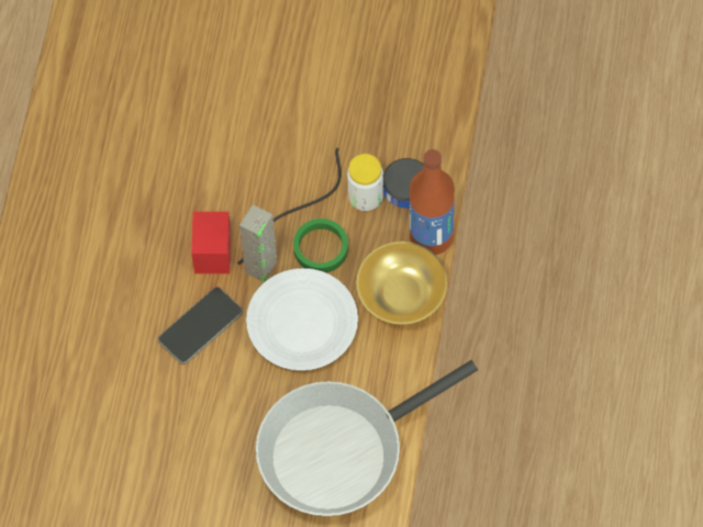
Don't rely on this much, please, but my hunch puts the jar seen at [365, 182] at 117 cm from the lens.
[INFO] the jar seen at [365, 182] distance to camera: 511 cm
